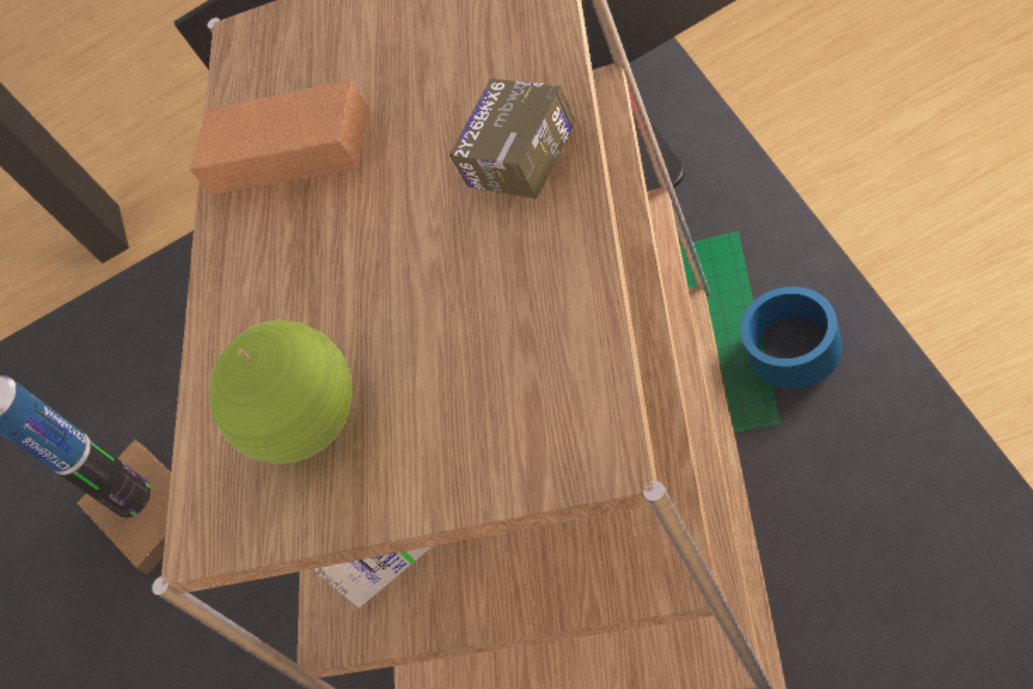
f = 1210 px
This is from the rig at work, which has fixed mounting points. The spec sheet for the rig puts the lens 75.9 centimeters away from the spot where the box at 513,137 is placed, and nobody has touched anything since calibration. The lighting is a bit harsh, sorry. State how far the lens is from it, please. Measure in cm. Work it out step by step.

Depth = 75.9 cm (from the question)
There's nothing to calculate: the depth is 75.9 cm.
